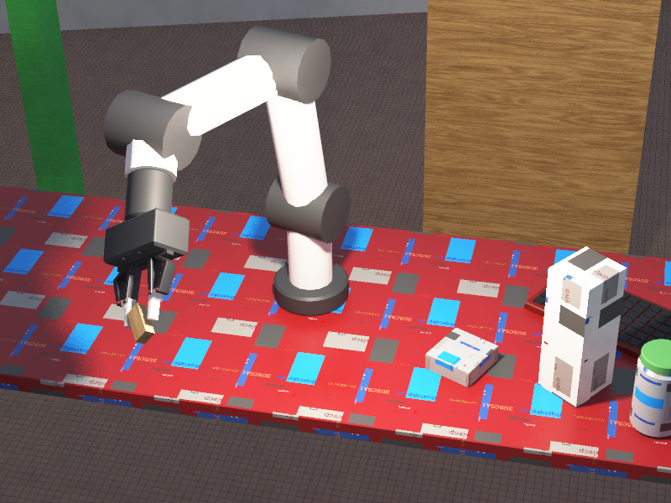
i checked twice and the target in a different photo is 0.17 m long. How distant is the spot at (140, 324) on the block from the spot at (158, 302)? About 0.04 m apart.
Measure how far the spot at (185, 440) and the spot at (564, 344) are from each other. Around 1.57 m, point to point.
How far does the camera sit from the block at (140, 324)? 1.64 m, roughly.
